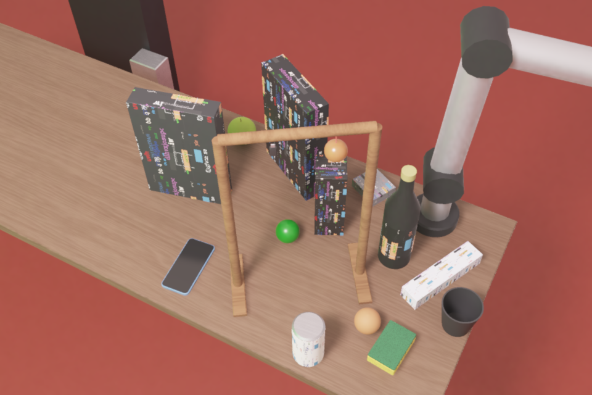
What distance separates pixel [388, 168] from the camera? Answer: Approximately 9.8 feet.
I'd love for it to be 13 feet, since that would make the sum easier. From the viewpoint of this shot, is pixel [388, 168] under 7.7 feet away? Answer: Nope.
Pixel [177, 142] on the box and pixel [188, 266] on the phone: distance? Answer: They're about 0.9 feet apart.
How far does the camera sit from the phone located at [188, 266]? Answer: The phone located at [188, 266] sits about 5.3 feet away.
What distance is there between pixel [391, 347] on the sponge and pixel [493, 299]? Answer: I'd say 4.1 feet.
